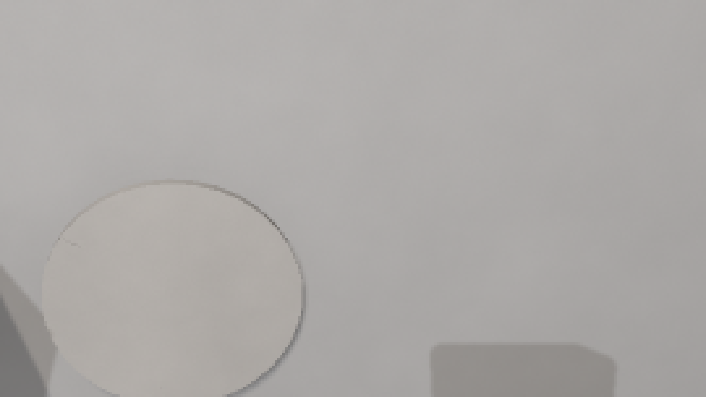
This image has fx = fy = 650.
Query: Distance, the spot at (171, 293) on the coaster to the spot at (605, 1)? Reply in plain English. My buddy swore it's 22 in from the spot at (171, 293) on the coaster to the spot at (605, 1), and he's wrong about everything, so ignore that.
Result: Around 6.4 in.
